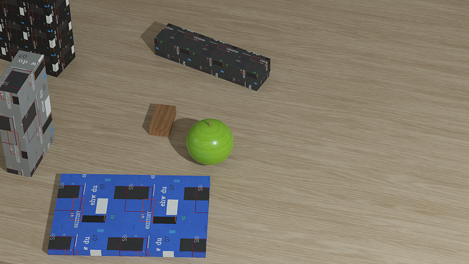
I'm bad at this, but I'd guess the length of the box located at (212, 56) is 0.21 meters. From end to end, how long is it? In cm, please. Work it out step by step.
Depth ≈ 219.2 cm
Endpoints: (156, 36), (268, 76)
Apparent size = sqrt((268 - 156)^2 + (76 - 36)^2) = 119 px
Focal length ≈ 1310 px
Real size = depth * apparent size / focal length = 219.2 * 119 / 1310 = 19.9 cm
